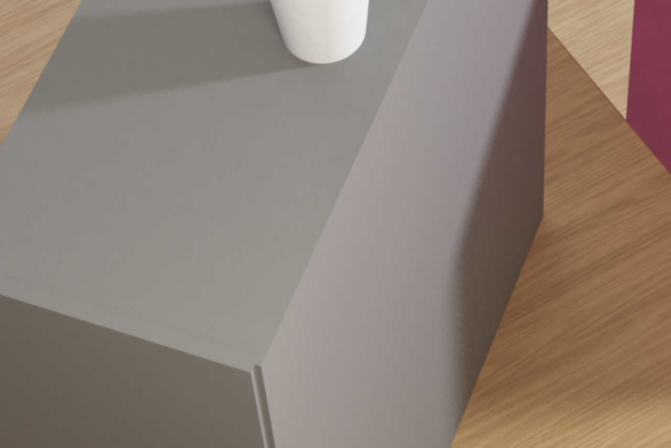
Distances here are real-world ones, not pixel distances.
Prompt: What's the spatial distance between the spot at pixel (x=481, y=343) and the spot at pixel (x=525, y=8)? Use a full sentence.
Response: Measured in 3D, the distance from the spot at pixel (x=481, y=343) to the spot at pixel (x=525, y=8) is 0.3 m.

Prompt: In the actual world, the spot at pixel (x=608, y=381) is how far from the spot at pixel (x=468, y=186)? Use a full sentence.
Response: Going straight from the spot at pixel (x=608, y=381) to the spot at pixel (x=468, y=186) covers 0.3 m.

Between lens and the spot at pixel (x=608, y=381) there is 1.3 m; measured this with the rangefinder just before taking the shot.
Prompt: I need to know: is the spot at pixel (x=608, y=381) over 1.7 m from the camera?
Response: nope

